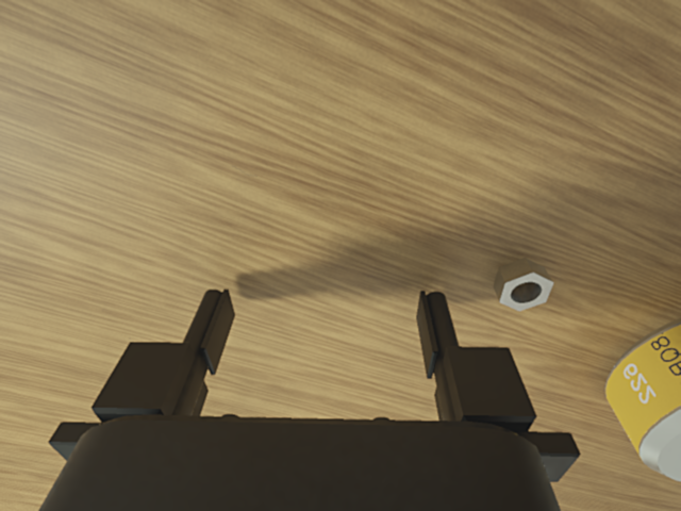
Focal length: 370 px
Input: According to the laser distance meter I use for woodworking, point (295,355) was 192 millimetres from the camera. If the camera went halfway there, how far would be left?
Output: 96 millimetres
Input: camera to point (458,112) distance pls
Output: 114 millimetres
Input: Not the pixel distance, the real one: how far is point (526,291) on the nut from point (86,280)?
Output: 189 millimetres
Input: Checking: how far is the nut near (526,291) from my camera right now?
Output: 154 millimetres
